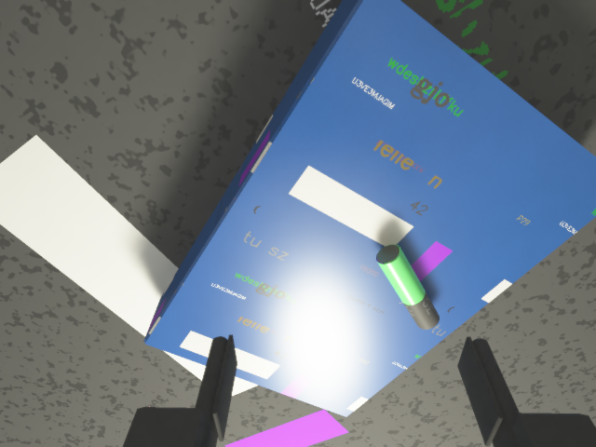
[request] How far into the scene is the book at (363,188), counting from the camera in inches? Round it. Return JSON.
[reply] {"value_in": 6}
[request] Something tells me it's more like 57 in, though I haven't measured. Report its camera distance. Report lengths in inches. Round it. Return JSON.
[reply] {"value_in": 6}
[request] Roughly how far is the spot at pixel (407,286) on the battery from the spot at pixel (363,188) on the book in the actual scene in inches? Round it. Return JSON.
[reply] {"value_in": 2}
